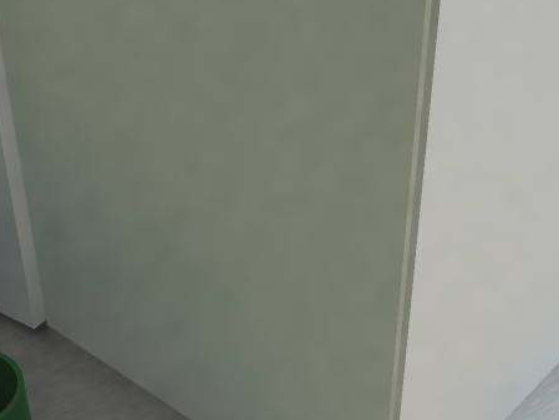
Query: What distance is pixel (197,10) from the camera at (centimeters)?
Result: 45.7
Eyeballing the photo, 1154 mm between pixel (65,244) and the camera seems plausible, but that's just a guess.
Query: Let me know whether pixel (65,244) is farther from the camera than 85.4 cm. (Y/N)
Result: N
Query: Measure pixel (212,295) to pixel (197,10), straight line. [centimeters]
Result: 15.7
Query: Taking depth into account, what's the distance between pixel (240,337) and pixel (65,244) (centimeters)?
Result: 14.2
